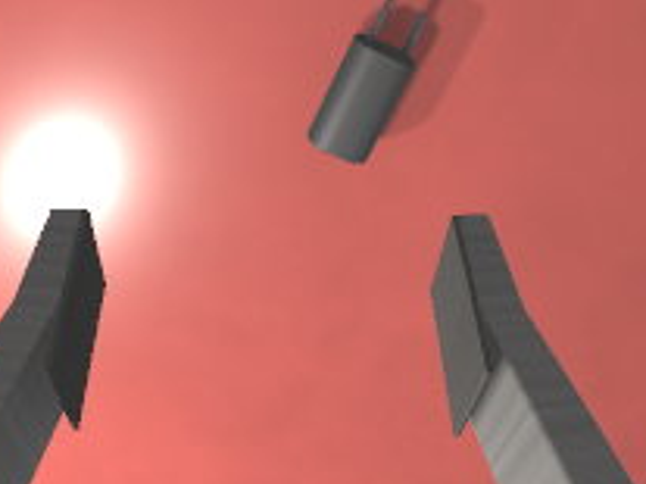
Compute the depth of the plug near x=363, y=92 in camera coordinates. 0.231 m.
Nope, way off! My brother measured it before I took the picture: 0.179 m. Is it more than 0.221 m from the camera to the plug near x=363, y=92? Nope.
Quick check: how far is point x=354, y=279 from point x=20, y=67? 0.121 m.
